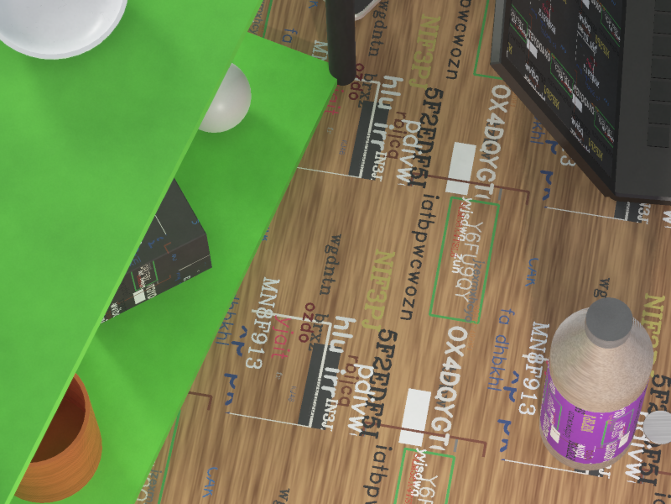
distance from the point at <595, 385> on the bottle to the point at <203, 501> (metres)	0.3
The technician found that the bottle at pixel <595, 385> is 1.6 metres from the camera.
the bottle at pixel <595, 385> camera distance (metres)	1.6
